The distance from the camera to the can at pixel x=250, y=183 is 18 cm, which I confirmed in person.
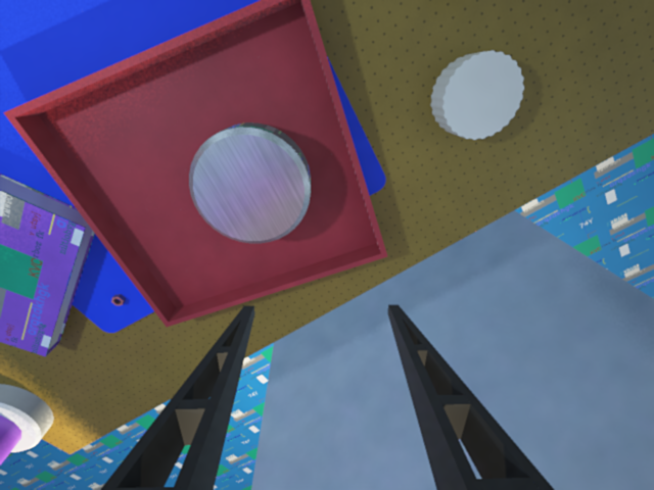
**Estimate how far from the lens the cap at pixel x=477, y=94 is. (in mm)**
It's 176 millimetres away.

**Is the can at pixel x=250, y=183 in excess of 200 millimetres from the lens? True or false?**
False.

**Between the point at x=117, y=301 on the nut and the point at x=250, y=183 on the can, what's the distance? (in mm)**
It comes to 157 millimetres.

